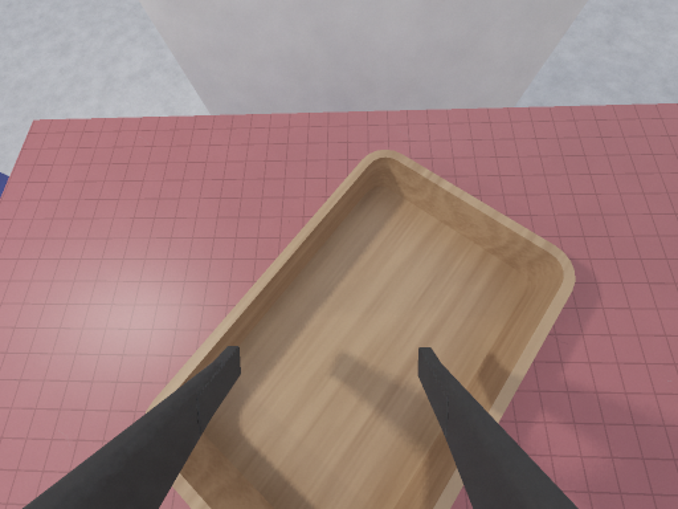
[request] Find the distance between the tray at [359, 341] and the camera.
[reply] 200 mm, roughly.
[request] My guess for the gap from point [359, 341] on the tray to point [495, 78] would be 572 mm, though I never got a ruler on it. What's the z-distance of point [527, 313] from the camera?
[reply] About 180 mm.
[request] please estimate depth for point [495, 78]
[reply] Point [495, 78] sits about 557 mm away.
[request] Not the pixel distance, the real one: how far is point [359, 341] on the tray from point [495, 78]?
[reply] Approximately 627 mm.
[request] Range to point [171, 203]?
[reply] I'd say 244 mm.
